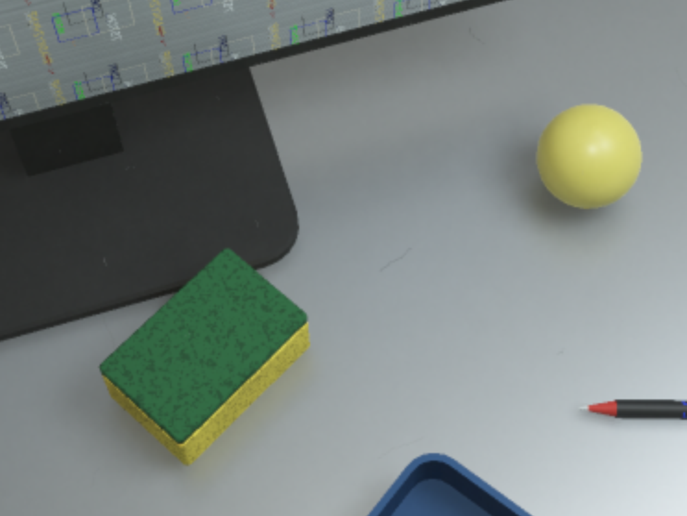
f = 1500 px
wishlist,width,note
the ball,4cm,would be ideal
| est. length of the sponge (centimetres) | 10 |
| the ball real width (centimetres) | 5 |
